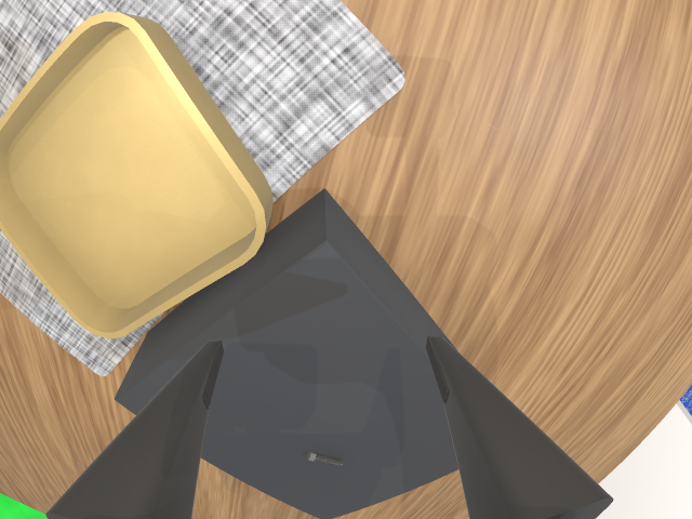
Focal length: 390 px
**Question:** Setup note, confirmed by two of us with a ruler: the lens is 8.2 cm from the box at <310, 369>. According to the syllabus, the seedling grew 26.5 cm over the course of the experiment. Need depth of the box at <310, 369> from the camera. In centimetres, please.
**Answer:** 8.2

